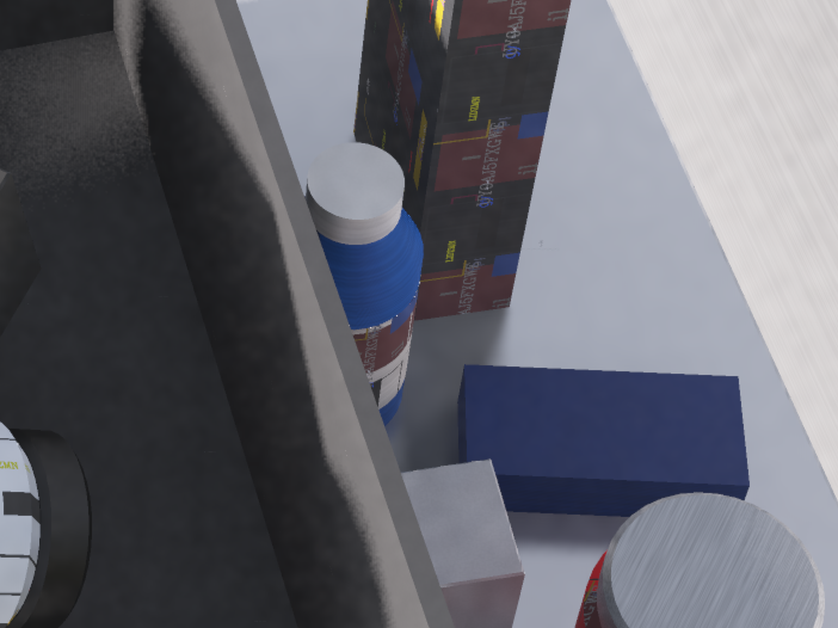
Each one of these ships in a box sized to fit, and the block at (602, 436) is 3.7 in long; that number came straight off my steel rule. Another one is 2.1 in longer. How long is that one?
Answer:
5.8 in
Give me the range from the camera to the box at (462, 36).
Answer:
about 30.6 in
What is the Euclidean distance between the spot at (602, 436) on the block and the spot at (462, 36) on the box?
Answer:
about 6 in
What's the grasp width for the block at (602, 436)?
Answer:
about 1.9 in
